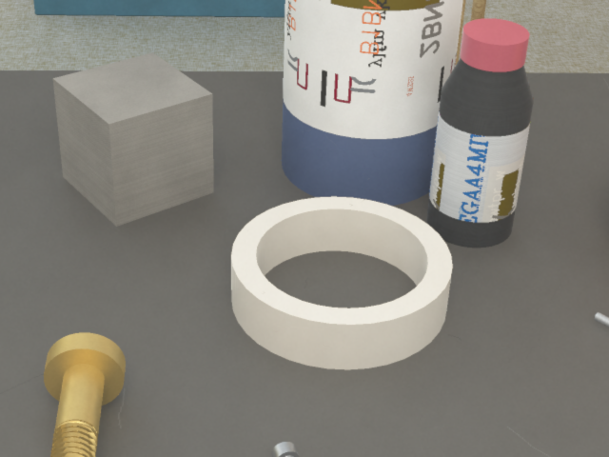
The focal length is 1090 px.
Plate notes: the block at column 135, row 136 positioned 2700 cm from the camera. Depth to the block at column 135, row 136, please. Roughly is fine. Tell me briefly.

I think there's been a mix-up: it looks like 52 cm, not 2700 cm.

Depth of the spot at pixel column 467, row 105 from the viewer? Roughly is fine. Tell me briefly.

About 49 cm from the camera.

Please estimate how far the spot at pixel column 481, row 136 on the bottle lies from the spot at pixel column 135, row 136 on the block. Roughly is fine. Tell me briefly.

They're about 16 cm apart.

